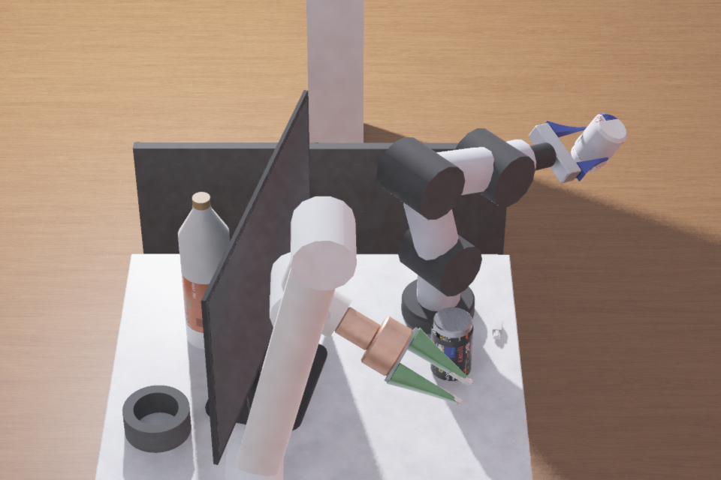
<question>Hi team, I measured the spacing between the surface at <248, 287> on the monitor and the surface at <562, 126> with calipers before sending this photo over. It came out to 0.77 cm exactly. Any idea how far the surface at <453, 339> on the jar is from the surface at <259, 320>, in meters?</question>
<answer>about 0.34 meters</answer>
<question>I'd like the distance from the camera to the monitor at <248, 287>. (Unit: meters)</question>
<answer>about 2.75 meters</answer>
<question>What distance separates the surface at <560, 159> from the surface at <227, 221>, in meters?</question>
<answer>about 0.74 meters</answer>
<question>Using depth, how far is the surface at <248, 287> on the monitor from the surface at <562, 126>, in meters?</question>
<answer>Roughly 0.77 meters. The 0.77 cm figure must have the wrong number or unit.</answer>
